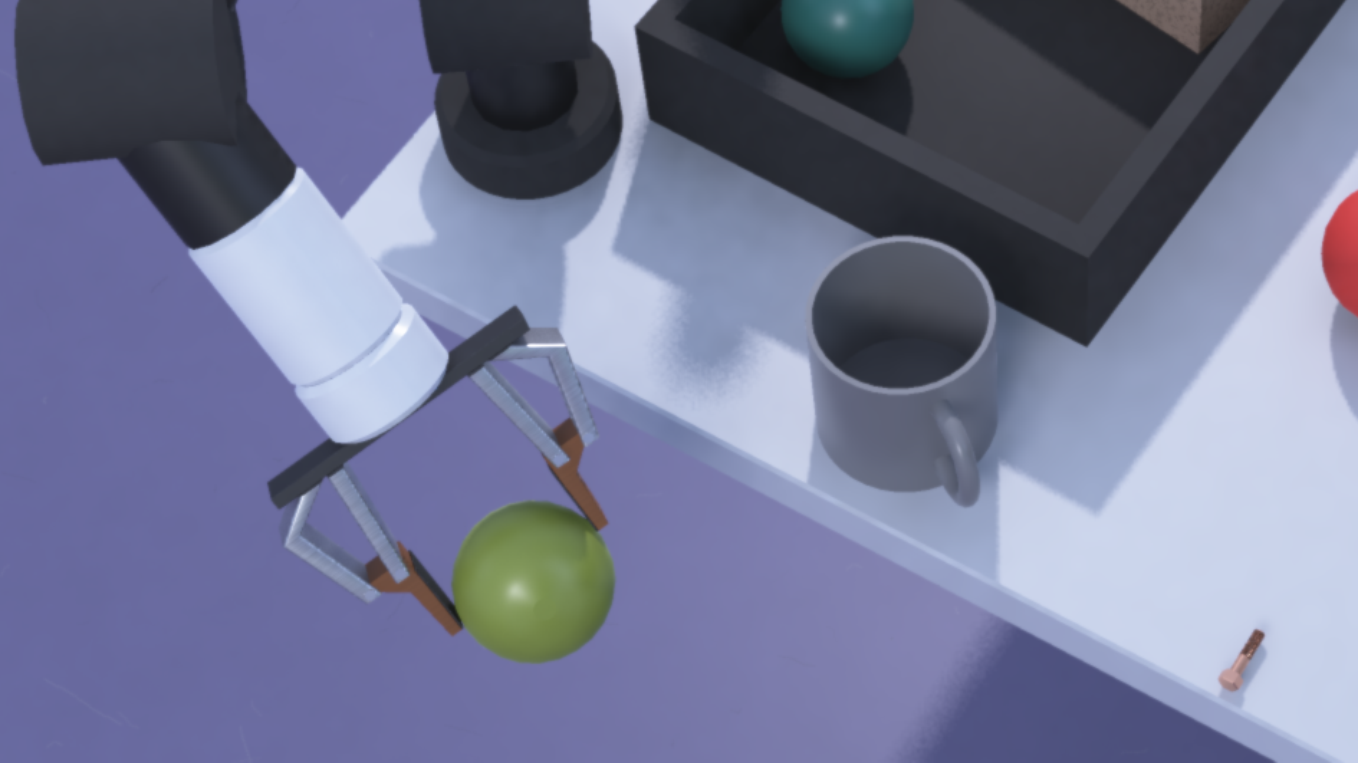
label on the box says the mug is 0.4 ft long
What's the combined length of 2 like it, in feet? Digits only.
0.8
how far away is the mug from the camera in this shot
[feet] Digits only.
5.5
